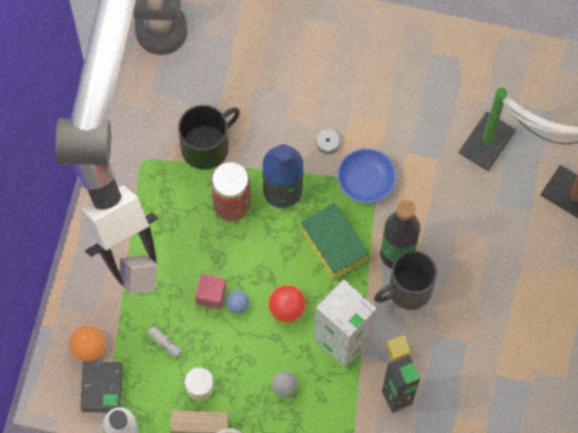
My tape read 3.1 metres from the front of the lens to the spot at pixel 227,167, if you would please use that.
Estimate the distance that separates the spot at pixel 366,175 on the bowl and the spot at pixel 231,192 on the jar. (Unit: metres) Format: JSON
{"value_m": 0.28}

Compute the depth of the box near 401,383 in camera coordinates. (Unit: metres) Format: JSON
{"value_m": 2.92}

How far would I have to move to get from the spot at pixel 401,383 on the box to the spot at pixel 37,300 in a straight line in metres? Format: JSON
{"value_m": 1.34}

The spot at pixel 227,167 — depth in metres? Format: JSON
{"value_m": 3.1}

